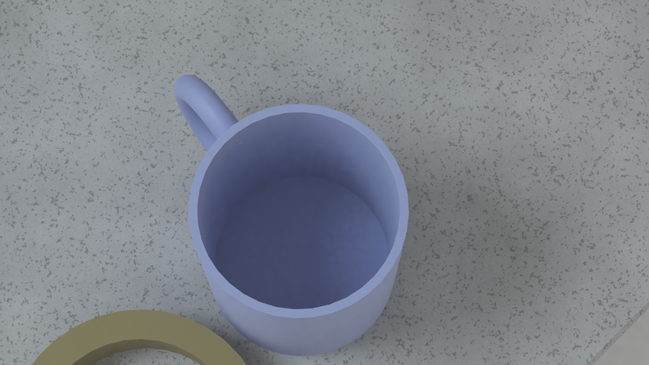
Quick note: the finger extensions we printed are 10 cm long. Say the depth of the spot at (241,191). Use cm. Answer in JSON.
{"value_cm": 59.3}
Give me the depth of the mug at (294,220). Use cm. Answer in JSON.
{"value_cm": 60.4}
